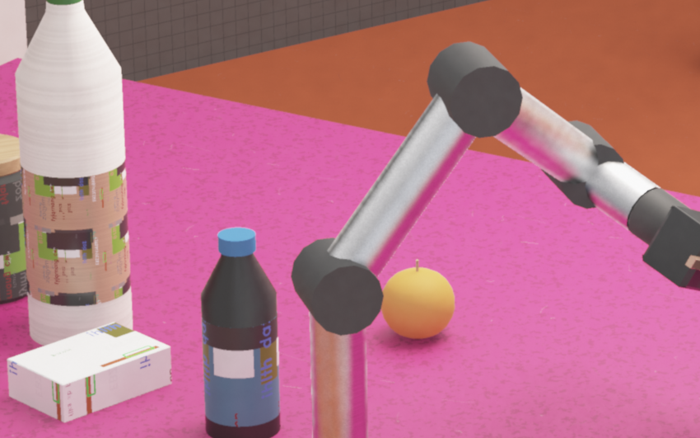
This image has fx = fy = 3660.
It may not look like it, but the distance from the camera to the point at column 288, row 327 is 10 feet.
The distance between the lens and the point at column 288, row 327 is 10 feet.
